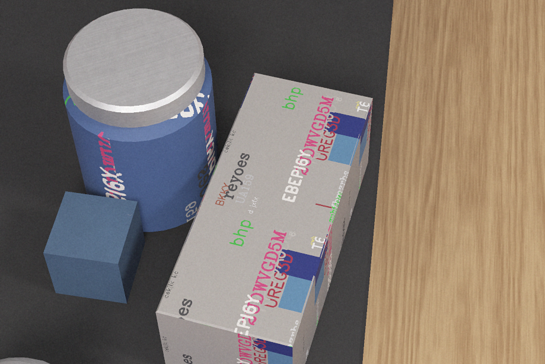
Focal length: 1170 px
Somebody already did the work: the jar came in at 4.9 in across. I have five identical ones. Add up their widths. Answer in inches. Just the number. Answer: 24.5
